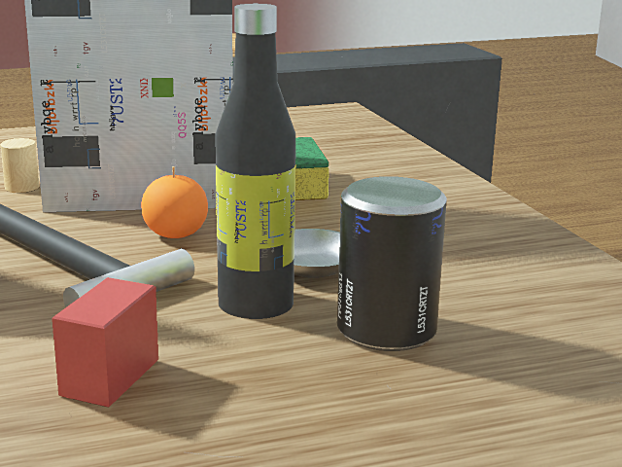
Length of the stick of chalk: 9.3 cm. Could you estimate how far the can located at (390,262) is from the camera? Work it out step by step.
Actual size ≈ 12.5 cm
Opposite edges: (385, 350), (395, 177)
Size in the image = √((395 - 385)² + (350 - 177)²) = 173 px
Focal length ≈ 980 px
Distance = focal length × actual size / size in the image = 980 × 12.5 / 173 = 70.8 cm
